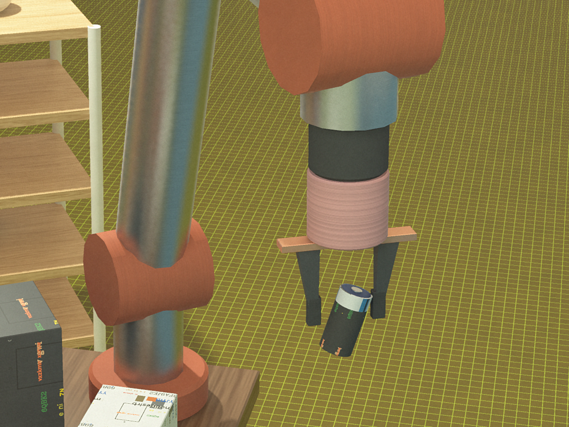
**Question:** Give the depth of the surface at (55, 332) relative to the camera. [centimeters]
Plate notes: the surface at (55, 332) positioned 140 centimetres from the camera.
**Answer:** 140 centimetres.

